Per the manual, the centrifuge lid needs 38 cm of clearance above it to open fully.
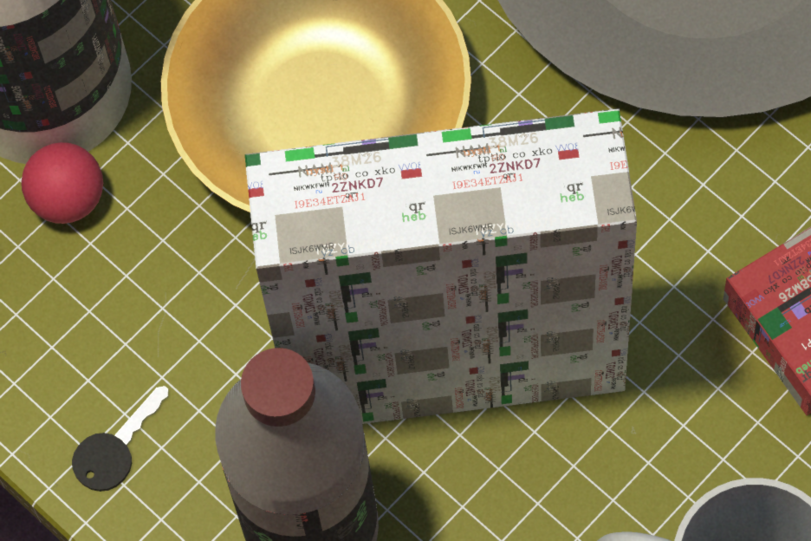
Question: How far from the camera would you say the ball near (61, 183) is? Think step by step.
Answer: True size ≈ 3.9 cm
Edges: (33, 211), (90, 154)
Size in the image = √((90 - 33)² + (211 - 154)²) = 81 px
Focal length ≈ 3030 px
Depth = focal length × true size / size in the image = 3030 × 3.9 / 81 = 145.9 cm
